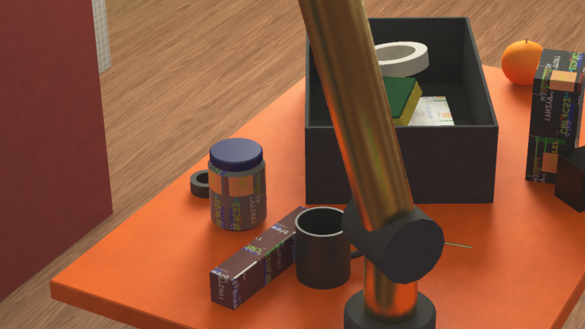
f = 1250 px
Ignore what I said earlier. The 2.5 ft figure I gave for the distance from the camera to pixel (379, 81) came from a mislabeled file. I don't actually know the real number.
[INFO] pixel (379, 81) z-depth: 4.2 ft
